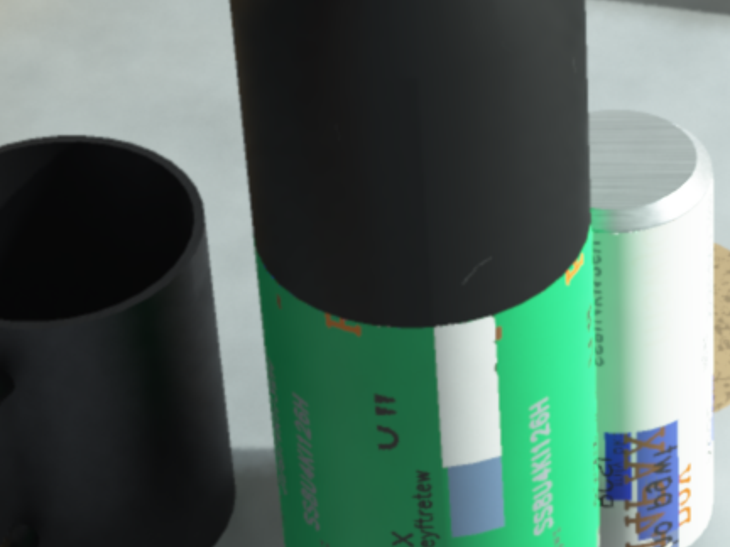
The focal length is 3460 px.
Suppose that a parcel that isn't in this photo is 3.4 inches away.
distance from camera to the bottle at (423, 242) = 33.4 inches
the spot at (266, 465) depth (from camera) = 41.7 inches
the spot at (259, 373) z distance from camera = 43 inches
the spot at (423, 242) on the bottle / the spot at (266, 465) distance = 8.9 inches
